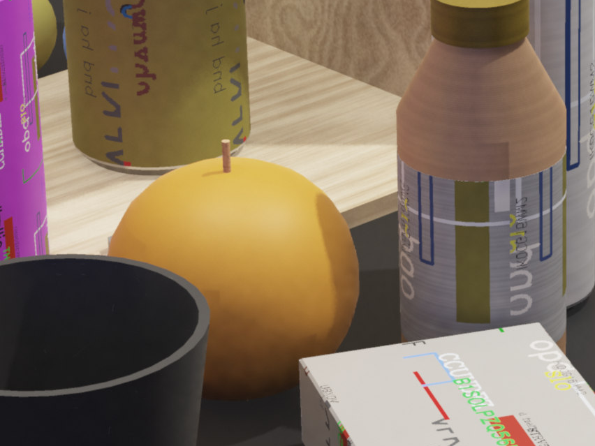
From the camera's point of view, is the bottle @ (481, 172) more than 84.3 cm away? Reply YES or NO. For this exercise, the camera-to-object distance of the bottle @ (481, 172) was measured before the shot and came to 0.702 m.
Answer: NO.
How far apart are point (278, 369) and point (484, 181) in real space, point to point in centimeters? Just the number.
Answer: 6.4
